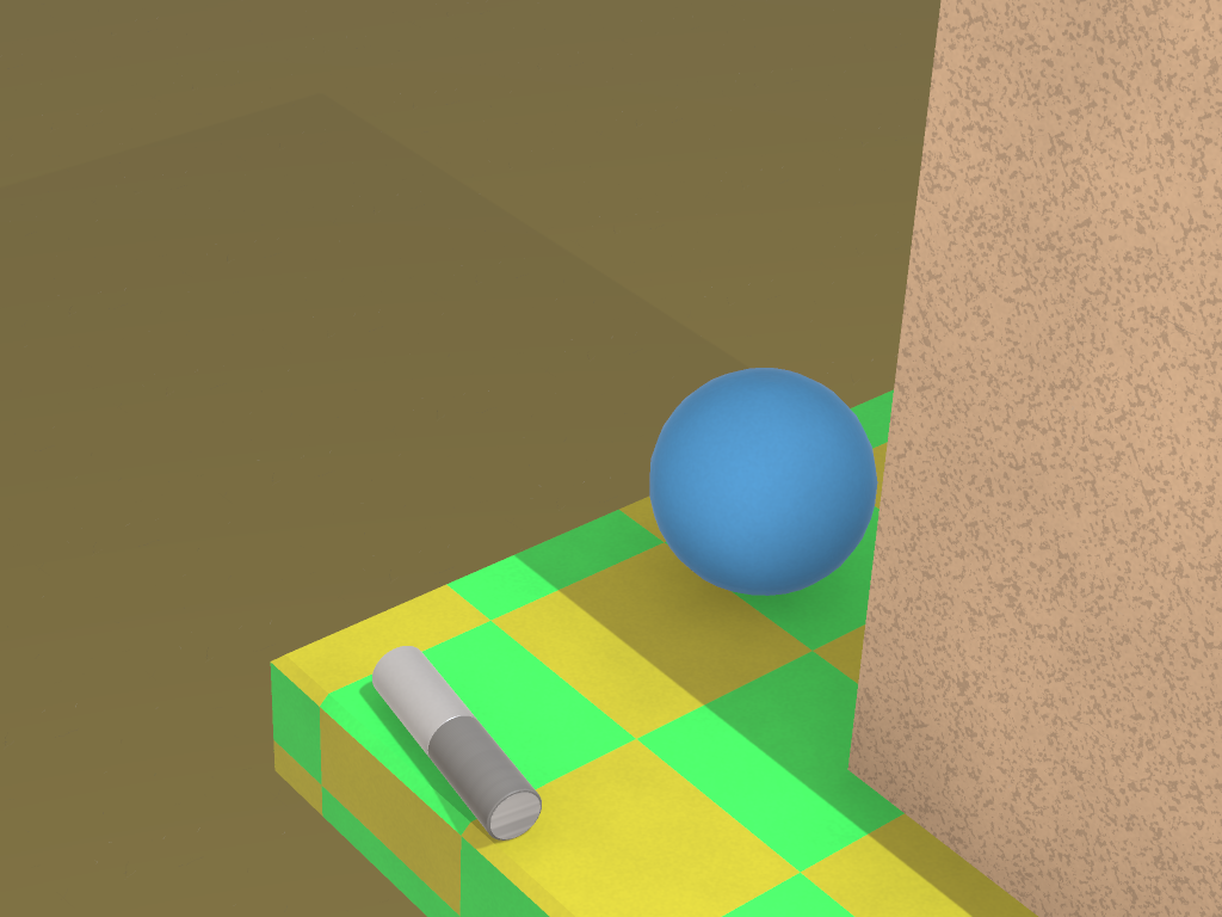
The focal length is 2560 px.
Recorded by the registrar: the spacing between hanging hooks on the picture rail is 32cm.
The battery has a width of 1cm.
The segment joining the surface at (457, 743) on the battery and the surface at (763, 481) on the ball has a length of 7.4cm.
